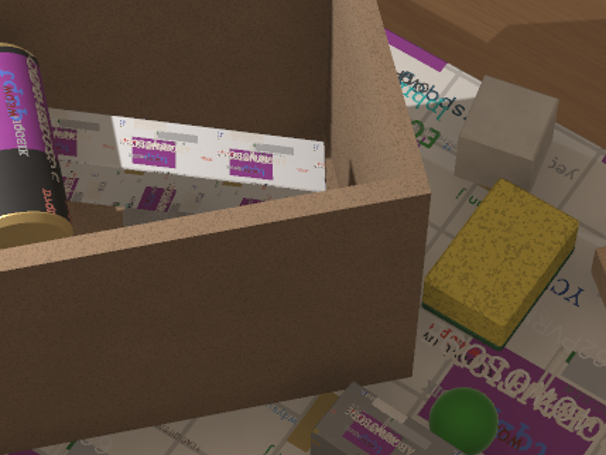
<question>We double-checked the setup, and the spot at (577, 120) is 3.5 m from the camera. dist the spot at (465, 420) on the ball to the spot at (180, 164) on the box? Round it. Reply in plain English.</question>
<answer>The spot at (465, 420) on the ball and the spot at (180, 164) on the box are 0.3 m apart.</answer>
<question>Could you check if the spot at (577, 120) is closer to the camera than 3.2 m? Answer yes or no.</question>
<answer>no</answer>
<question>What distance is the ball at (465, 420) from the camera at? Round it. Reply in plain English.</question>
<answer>The ball at (465, 420) sits 2.1 m from the camera.</answer>
